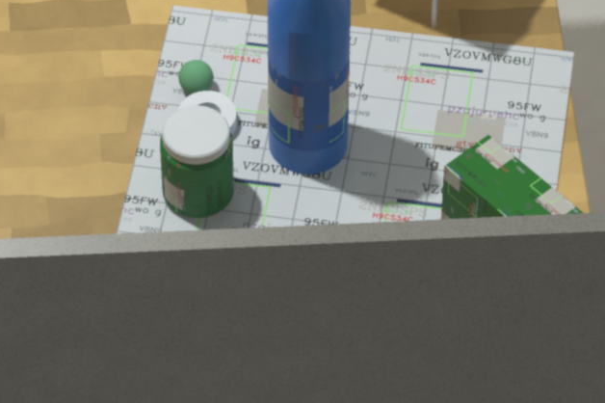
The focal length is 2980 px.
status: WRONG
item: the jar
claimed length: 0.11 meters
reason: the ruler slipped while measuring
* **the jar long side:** 0.12 meters.
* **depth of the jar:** 3.17 meters.
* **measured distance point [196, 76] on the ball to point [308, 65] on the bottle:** 0.22 meters.
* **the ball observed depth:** 3.33 meters.
